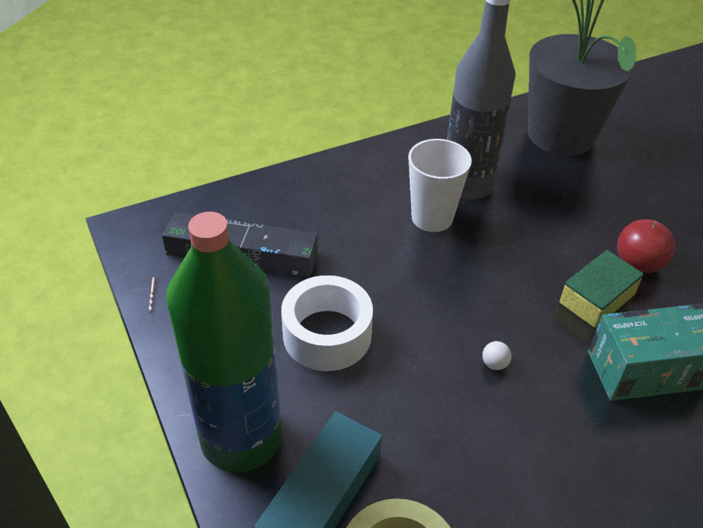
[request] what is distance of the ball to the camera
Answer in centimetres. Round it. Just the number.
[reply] 88
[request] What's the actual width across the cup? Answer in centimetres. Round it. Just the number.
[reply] 7
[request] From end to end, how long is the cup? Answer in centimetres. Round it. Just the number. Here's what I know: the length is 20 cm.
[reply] 20
